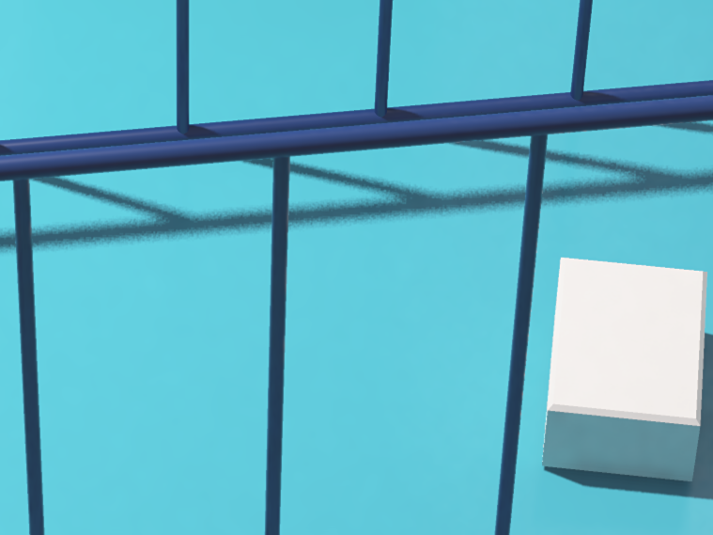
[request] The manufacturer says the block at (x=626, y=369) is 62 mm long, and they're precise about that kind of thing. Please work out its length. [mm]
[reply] 62
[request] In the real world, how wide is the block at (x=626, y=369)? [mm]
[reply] 41
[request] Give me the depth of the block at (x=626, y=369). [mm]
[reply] 998
